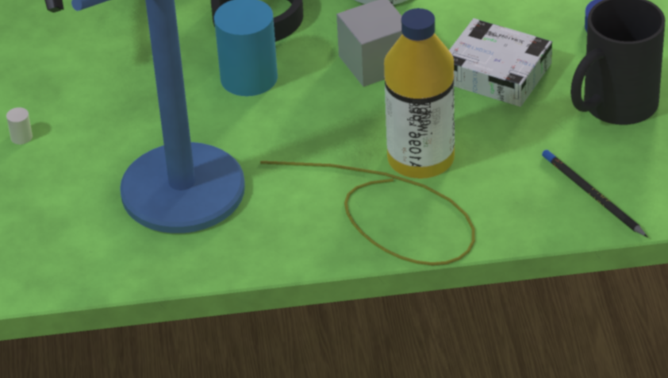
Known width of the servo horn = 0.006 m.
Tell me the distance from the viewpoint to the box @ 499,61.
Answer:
2.1 m
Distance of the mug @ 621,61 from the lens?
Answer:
2.02 m
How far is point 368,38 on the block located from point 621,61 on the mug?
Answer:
0.25 m
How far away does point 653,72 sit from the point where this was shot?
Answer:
2.04 m
